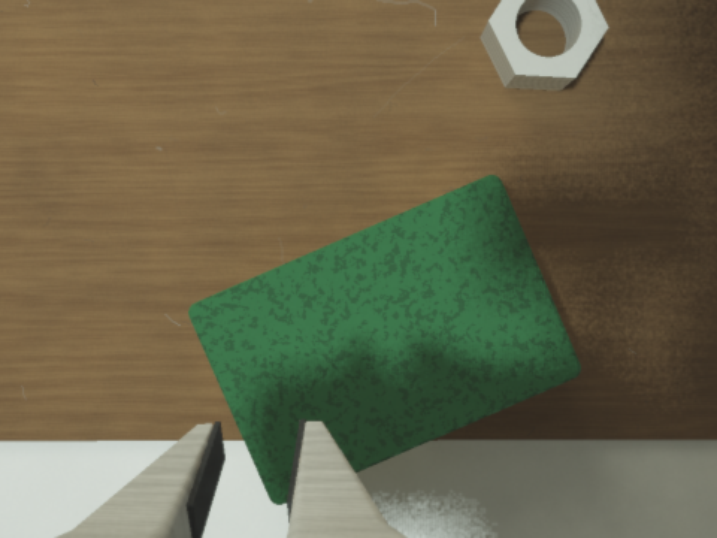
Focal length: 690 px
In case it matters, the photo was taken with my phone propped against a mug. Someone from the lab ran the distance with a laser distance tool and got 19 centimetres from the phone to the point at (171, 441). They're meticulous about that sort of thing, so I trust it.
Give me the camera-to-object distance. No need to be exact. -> 19 centimetres
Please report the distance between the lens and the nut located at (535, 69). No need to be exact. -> 17 centimetres
